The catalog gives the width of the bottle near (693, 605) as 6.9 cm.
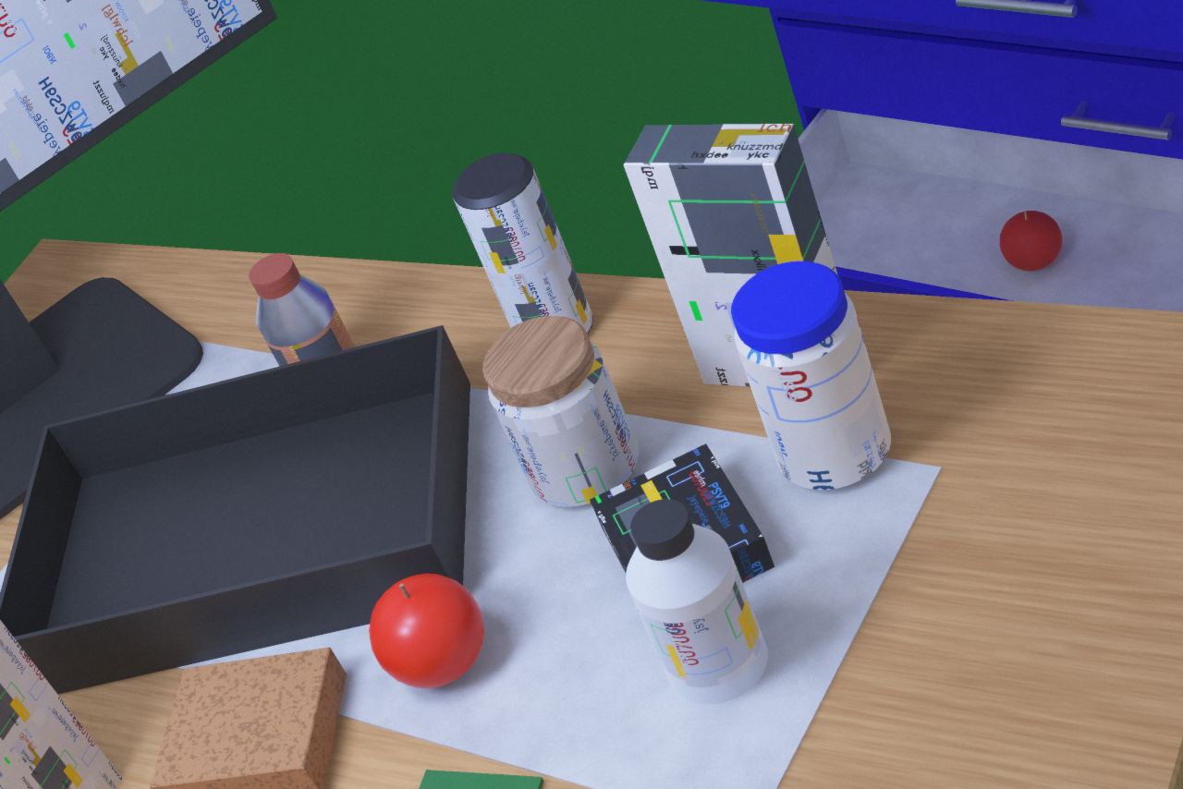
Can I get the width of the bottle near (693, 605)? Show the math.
Real size = 6.9 cm (given)
So the width is 6.9 cm.
